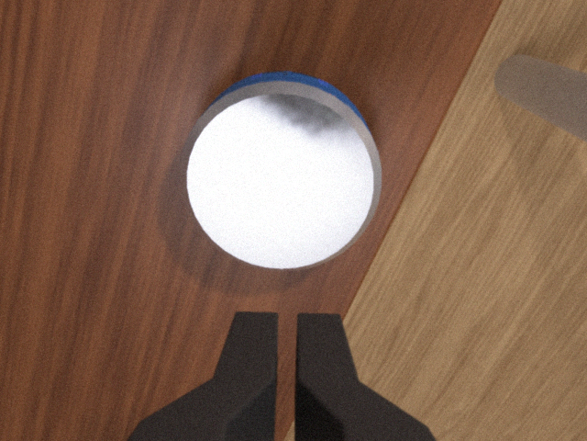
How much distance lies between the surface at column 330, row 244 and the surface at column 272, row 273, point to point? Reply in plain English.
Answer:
A string stretched from the surface at column 330, row 244 to the surface at column 272, row 273 would measure 5.7 centimeters.
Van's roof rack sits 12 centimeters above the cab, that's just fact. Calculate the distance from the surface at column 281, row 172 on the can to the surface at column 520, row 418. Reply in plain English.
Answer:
In the real scene, the surface at column 281, row 172 on the can and the surface at column 520, row 418 are separated by 149 centimeters, point to point.
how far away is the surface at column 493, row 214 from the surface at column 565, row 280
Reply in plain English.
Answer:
A straight line from the surface at column 565, row 280 to the surface at column 493, row 214 would be 27.2 centimeters long.
